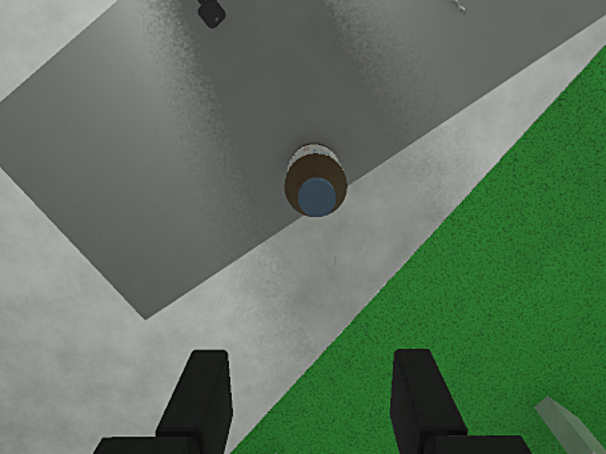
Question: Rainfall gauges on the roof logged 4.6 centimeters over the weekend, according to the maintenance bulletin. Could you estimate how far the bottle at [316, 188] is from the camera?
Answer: It's about 31.5 centimeters away.

